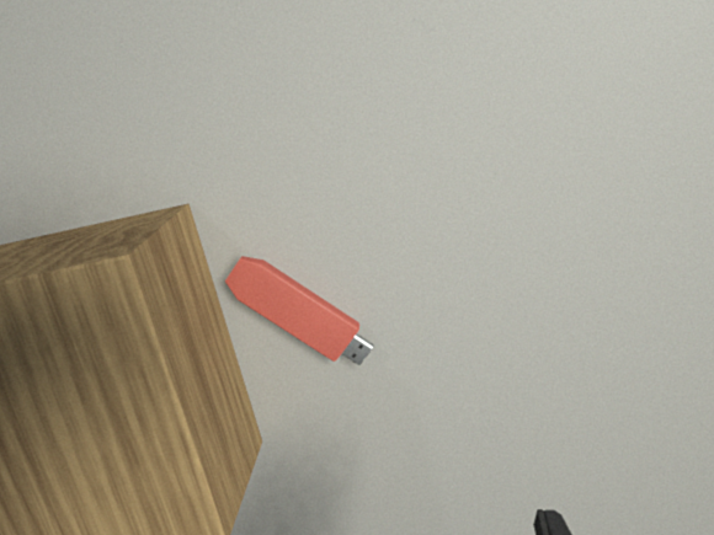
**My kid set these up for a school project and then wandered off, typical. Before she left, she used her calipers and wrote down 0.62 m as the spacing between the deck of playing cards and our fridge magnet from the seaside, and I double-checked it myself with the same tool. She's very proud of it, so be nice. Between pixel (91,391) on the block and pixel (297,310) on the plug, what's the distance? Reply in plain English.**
It comes to 0.064 m.

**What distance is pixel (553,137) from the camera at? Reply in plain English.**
I'd estimate 0.209 m.

